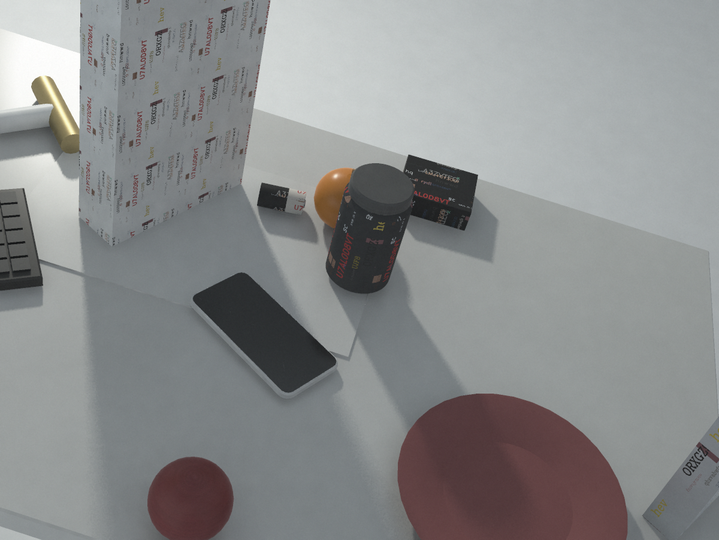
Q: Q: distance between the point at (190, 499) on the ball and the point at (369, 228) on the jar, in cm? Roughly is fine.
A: Approximately 32 cm
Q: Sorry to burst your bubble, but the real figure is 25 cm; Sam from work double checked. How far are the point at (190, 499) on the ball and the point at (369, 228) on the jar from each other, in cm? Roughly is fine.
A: 25 cm
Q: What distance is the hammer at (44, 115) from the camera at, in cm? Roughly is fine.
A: Approximately 82 cm
